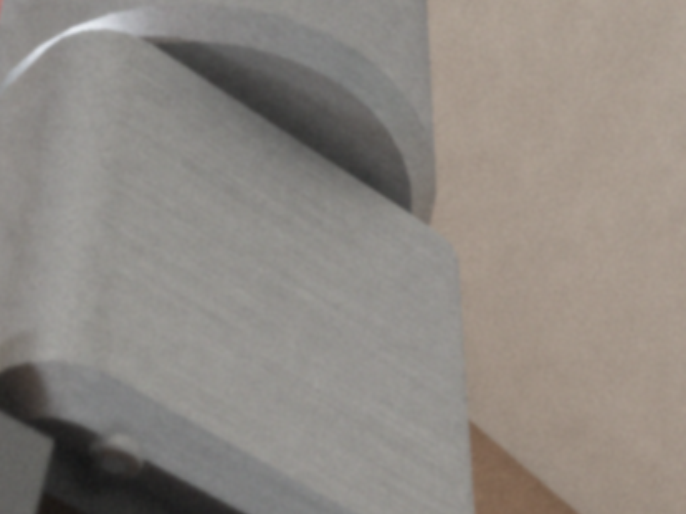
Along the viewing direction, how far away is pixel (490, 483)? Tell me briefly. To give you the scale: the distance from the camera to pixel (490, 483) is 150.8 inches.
150.8 inches from the camera.
